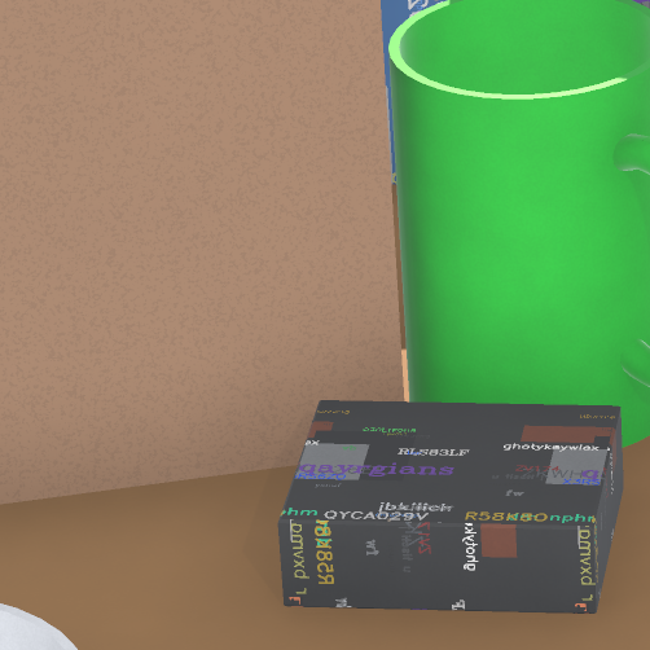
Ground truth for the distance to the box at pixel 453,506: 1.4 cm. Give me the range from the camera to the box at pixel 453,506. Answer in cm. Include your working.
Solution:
1.4 cm can't be right, so I'll go by the picture.
Physical span ≈ 9.4 cm
Edges: (285, 502), (618, 510)
Span in the image = √((618 − 285)² + (510 − 502)²) = 333 px
Focal length ≈ 4990 px
Distance = focal length × physical span / span in the image = 4990 × 9.4 / 333 = 140.9 cm
